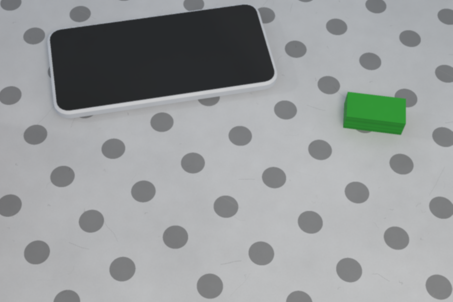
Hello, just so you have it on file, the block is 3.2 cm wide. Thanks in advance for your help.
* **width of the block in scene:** 3.2 cm
